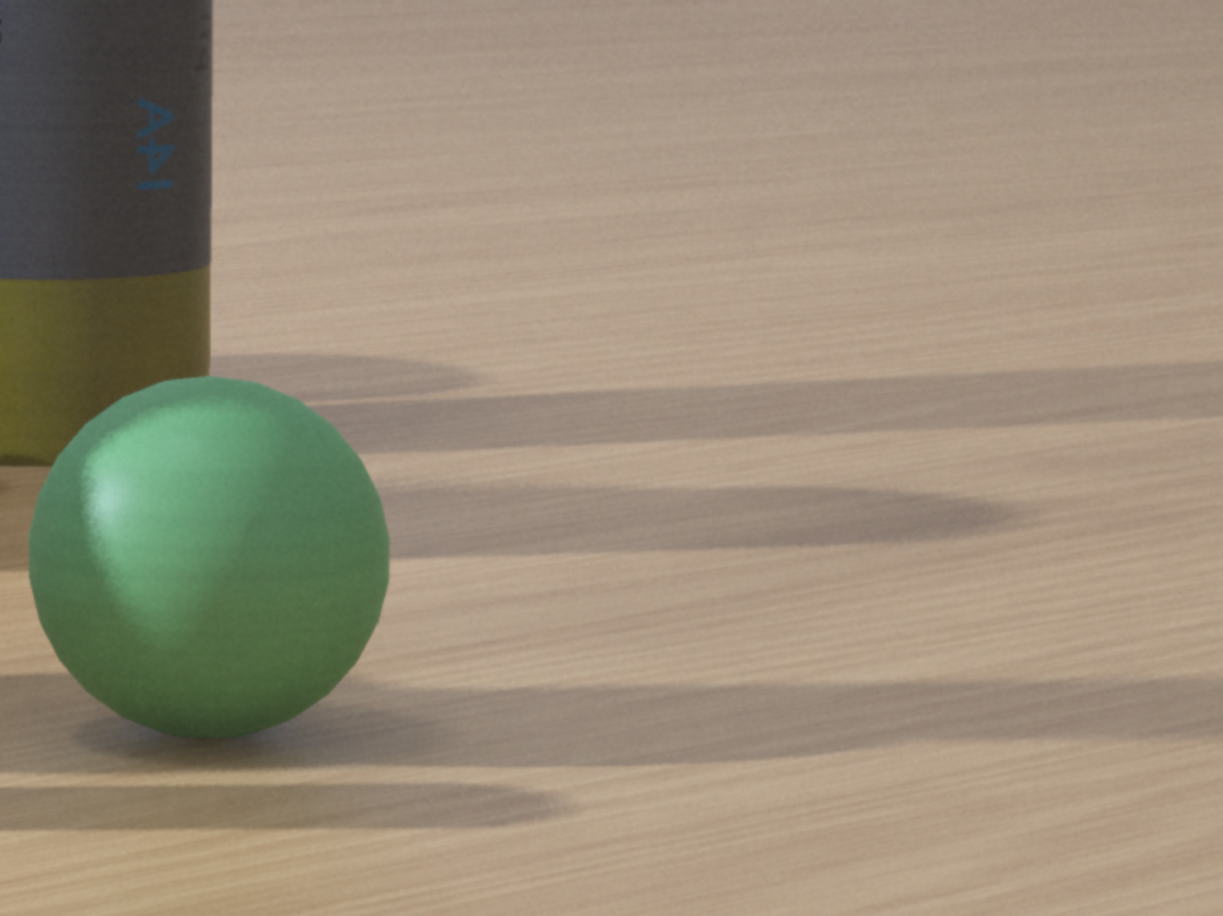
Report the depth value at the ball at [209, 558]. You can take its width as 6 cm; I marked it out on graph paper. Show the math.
Actual size ≈ 6.0 cm, as given
Endpoints: (29, 557), (388, 557)
Apparent size = 388 - 29 = 359 px
Focal length ≈ 5440 px
Distance = focal length * actual size / apparent size = 5440 * 6.0 / 359 = 90.9 cm
